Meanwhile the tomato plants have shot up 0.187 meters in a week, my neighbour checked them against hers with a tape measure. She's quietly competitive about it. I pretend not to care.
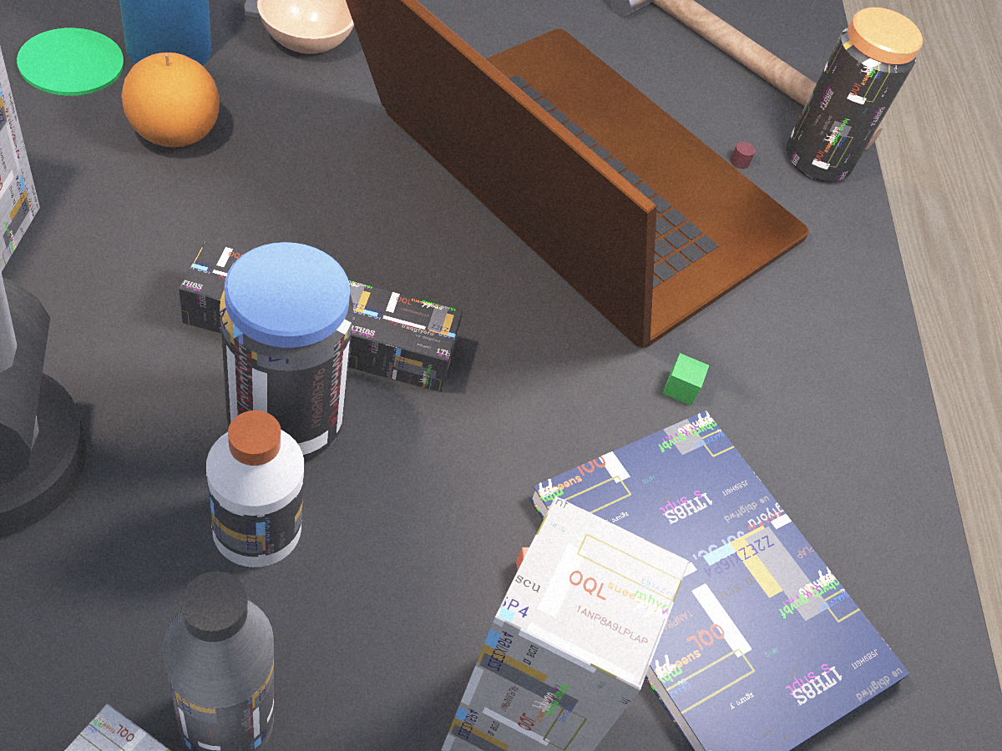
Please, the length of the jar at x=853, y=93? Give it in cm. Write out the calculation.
Depth ≈ 96.9 cm
Endpoints: (813, 177), (896, 13)
Apparent size = √((896 - 813)² + (177 - 13)²) = 184 px
Focal length ≈ 1070 px
True size = depth × apparent size / focal length = 96.9 × 184 / 1070 = 16.7 cm
